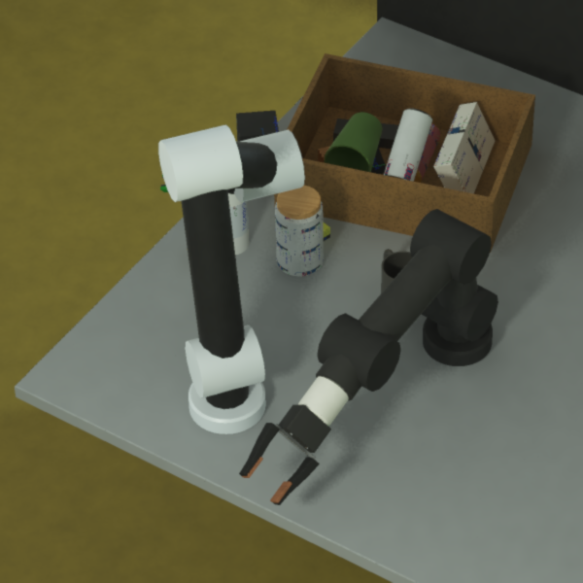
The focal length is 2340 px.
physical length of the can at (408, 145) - 13cm
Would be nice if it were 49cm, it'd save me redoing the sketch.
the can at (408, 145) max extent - 13cm
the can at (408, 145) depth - 410cm
